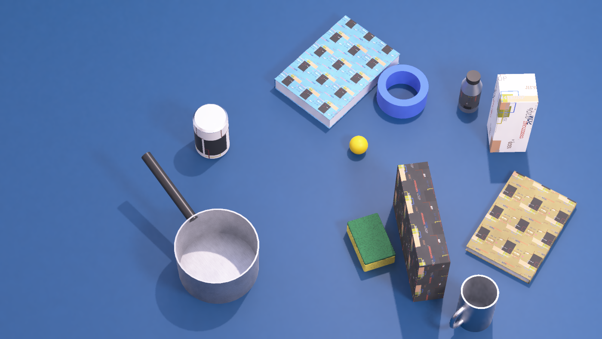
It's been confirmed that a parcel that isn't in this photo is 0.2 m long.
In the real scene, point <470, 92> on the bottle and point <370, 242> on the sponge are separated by 0.4 m, point to point.
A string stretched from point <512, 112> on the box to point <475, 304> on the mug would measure 0.4 m.
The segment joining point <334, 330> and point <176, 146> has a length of 0.5 m.
